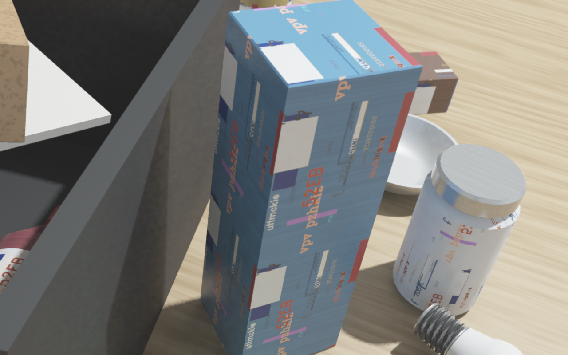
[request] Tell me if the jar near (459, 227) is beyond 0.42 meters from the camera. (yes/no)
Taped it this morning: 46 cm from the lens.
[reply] Yes
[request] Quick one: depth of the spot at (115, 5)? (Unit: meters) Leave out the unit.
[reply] 0.514
